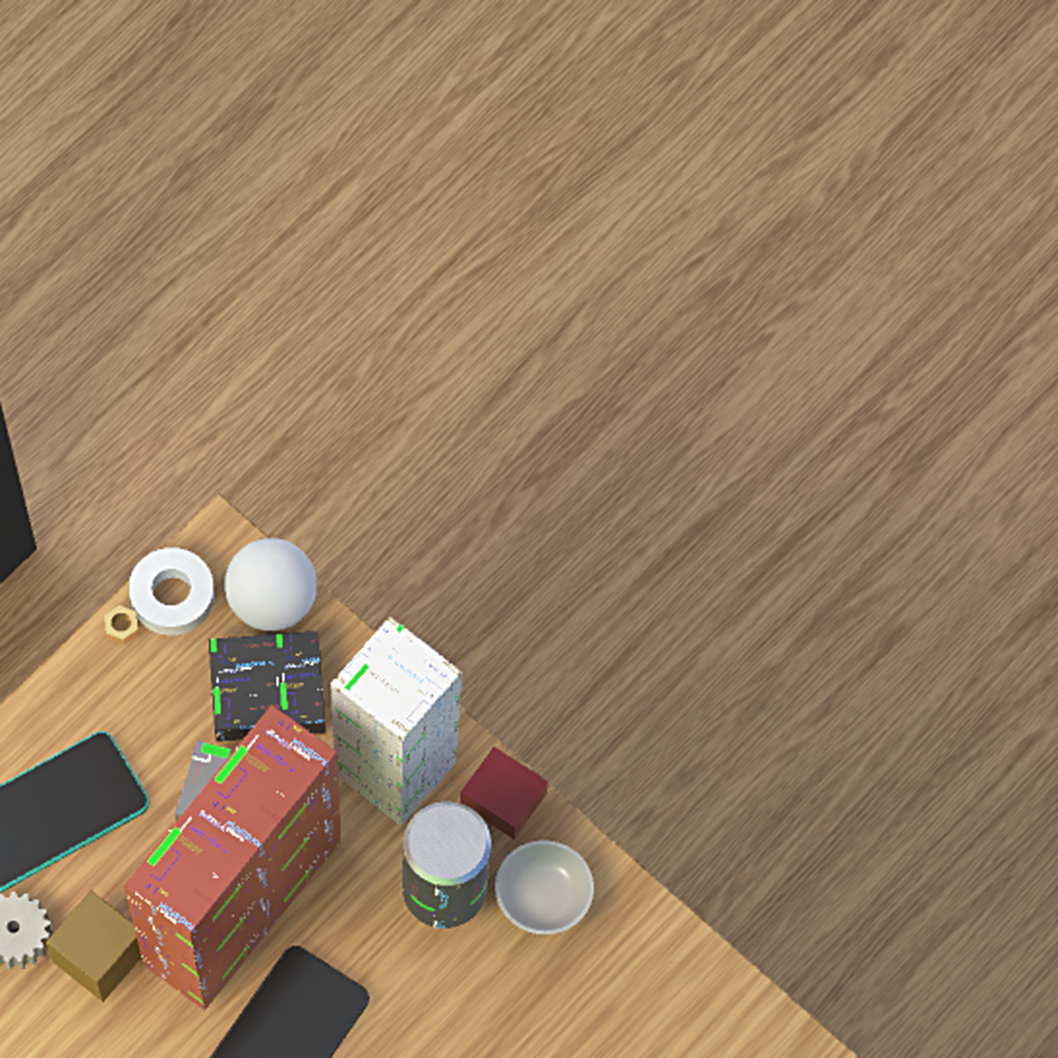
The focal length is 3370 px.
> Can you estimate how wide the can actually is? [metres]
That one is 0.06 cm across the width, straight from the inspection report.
0.06 cm can't be right. It looks like about 0.06 metres.
